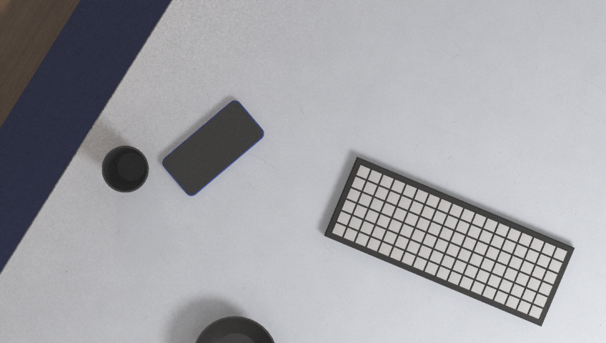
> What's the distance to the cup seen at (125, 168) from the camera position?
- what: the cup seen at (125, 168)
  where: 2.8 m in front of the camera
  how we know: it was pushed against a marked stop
2.8 m
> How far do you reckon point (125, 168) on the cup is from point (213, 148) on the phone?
0.14 m
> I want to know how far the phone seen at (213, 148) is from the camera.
2.79 m
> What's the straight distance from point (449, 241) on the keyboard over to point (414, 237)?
0.05 m
